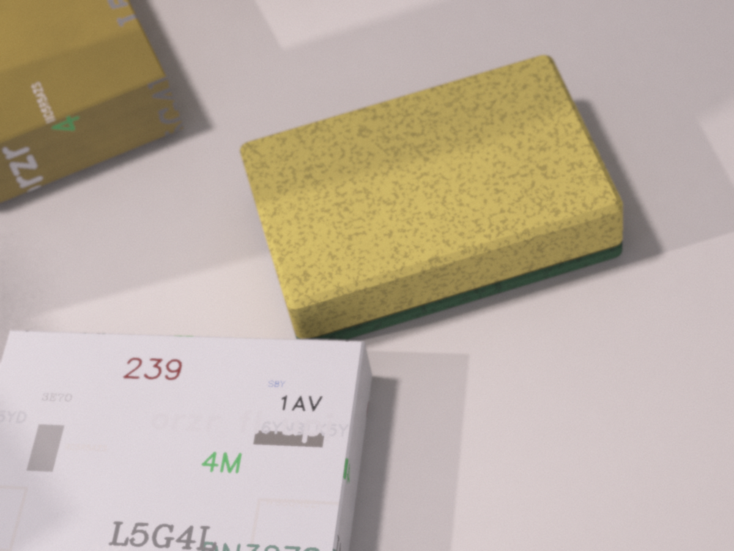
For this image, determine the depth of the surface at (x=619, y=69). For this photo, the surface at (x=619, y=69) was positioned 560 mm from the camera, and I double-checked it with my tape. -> 560 mm.
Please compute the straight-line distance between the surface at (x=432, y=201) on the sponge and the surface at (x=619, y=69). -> 102 mm.
